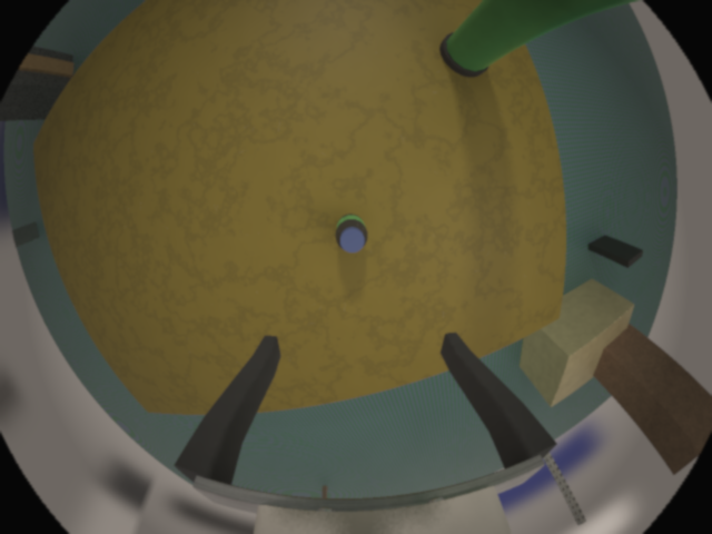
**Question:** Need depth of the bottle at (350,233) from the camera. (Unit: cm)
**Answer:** 29.5 cm.

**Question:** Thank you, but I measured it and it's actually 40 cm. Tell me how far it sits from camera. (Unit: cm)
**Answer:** 40 cm.

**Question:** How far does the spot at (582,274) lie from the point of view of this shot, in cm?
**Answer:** 172.6 cm.

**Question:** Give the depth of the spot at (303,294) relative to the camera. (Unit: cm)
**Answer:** 56.7 cm.

